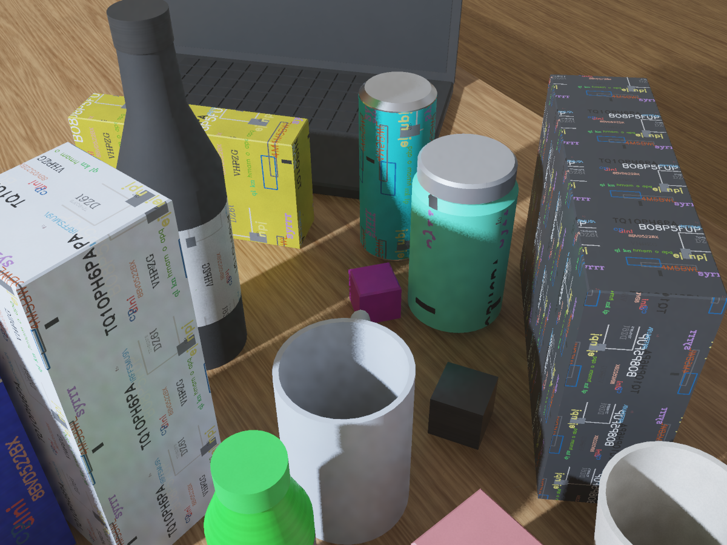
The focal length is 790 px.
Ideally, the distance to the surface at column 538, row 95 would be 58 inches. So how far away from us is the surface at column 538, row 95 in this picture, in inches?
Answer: 83.5 inches
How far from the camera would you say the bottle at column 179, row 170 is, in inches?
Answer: 16.6 inches
